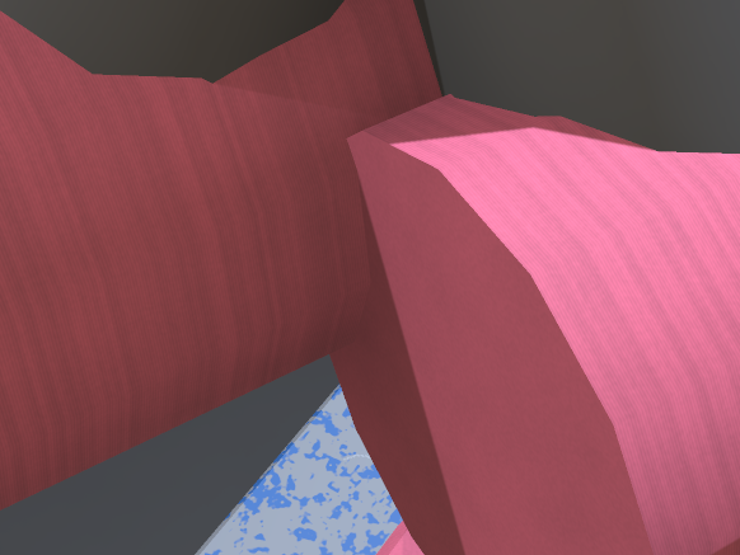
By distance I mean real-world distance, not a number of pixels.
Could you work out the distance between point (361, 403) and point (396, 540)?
approx. 12.2 cm
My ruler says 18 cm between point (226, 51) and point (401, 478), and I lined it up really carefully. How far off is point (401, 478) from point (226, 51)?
18 cm
